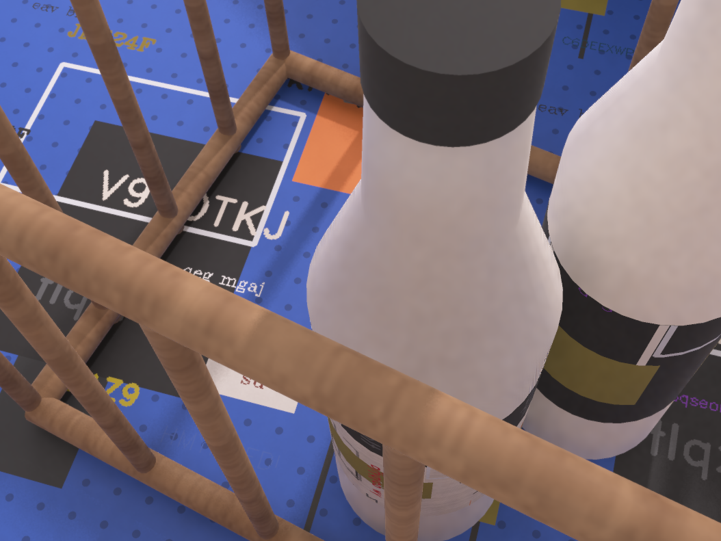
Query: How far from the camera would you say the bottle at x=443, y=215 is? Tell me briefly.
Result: The bottle at x=443, y=215 sits 16 cm from the camera.
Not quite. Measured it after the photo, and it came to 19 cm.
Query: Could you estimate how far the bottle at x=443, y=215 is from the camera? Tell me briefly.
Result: The depth of the bottle at x=443, y=215 is 19 cm.
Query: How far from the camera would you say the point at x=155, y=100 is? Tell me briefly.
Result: The range from the camera to the point at x=155, y=100 is 49 cm.
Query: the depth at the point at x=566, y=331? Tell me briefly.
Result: The range from the camera to the point at x=566, y=331 is 31 cm.
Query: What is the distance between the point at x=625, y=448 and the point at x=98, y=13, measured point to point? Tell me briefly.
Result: The Euclidean distance from the point at x=625, y=448 to the point at x=98, y=13 measures 27 cm.
